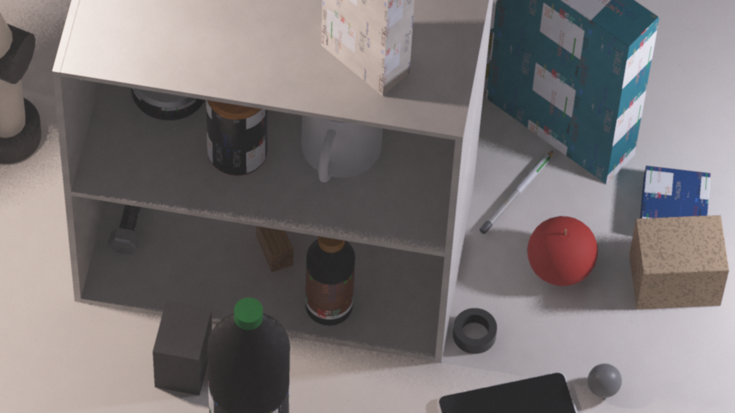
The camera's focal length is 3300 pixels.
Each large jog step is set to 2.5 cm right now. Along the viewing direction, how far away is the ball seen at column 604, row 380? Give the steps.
Actual span ≈ 3.8 cm
Edges: (587, 380), (621, 380)
Span in pixels = 621 - 587 = 34 px
Depth = focal length * actual span / span in pixels = 3300 * 3.8 / 34 = 368.8 cm
